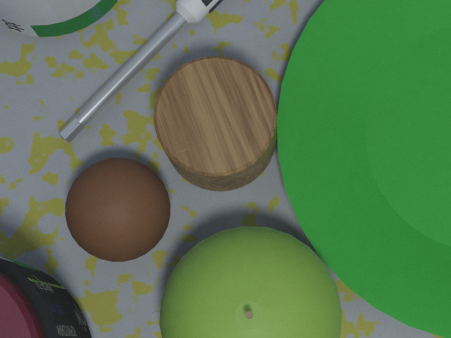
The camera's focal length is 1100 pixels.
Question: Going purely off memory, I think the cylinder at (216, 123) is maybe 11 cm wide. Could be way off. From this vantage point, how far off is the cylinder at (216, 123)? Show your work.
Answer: Real span ≈ 4.8 cm
Edges: (163, 150), (272, 95)
Span in the image = √((272 − 163)² + (150 − 95)²) = 122 px
Depth = focal length × real span ÷ span in the image = 1100 × 4.8 ÷ 122 = 43.3 cm
